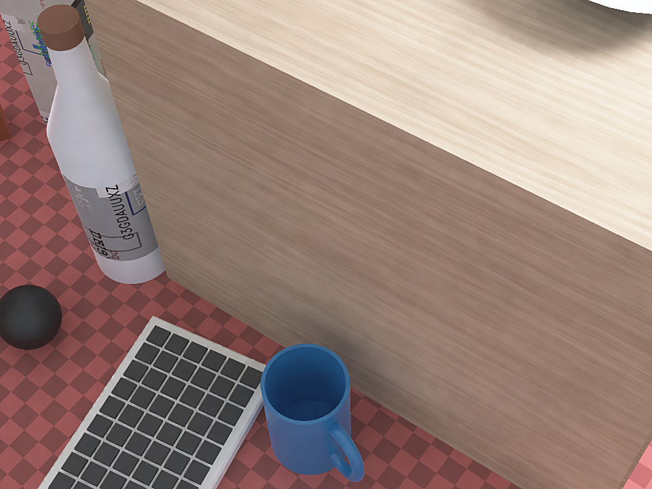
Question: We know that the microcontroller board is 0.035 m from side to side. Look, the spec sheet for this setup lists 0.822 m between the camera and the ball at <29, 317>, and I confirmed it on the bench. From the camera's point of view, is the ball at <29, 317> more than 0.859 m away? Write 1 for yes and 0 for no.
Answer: 0

